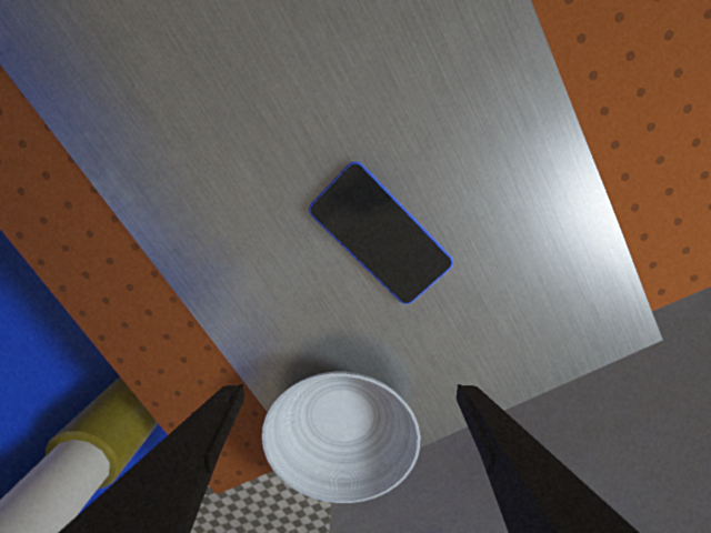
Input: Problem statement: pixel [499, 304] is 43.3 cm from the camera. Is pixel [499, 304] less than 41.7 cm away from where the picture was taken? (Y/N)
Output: N
